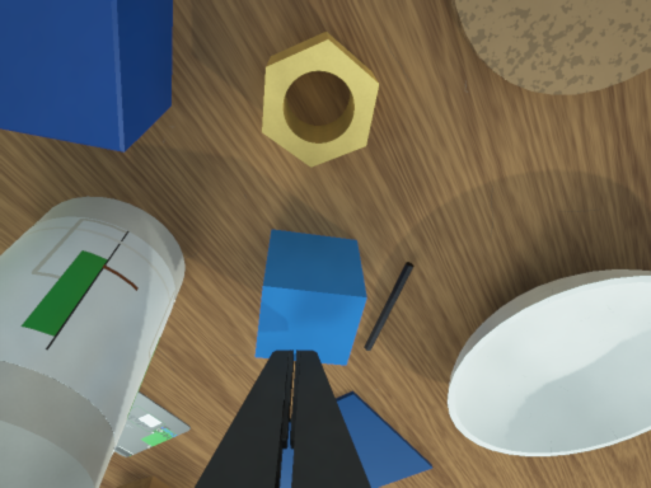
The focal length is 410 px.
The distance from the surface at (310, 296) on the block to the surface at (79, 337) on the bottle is 0.067 m.
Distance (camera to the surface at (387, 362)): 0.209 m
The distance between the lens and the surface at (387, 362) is 0.209 m.
